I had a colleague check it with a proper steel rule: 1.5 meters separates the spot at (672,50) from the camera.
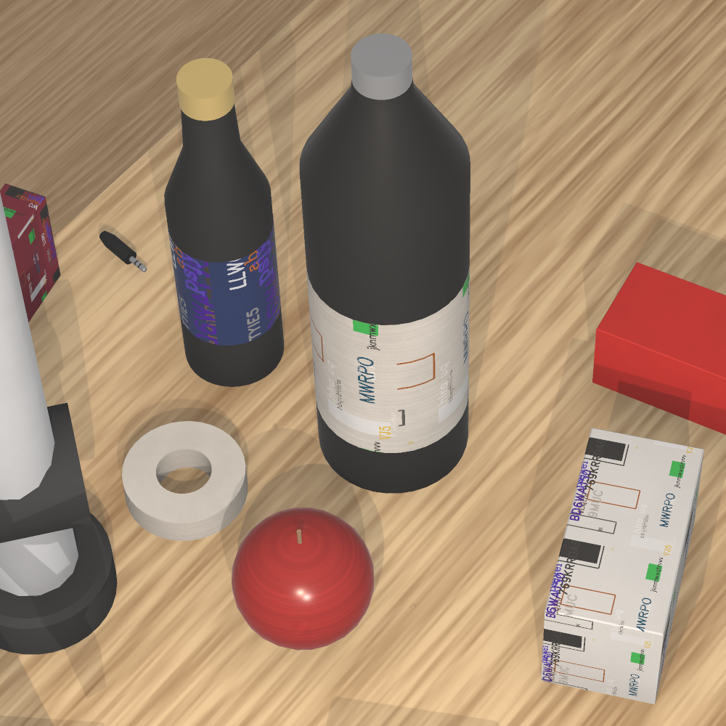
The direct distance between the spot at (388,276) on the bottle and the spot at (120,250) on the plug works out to 0.3 meters.
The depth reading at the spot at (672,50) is 1.5 meters.
